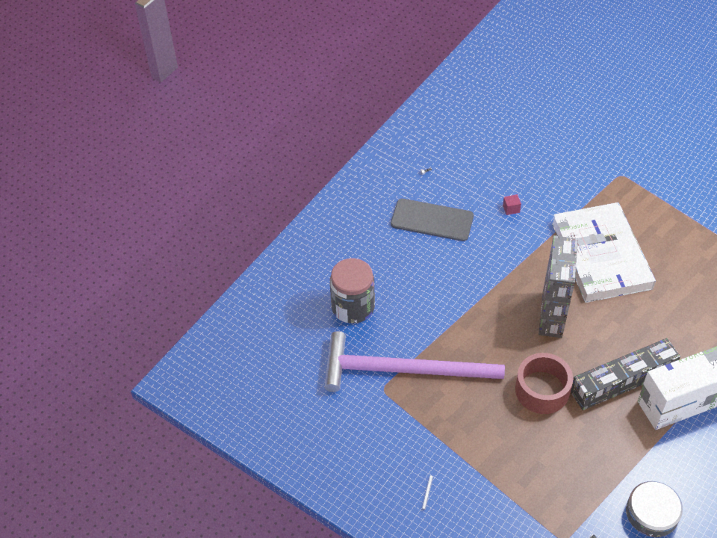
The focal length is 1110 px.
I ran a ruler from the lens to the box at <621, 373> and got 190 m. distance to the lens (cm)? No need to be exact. I think there's been a mix-up: it looks like 189 cm, not 190 m.
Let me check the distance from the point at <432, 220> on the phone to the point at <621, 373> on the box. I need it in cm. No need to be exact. Approx. 49 cm.
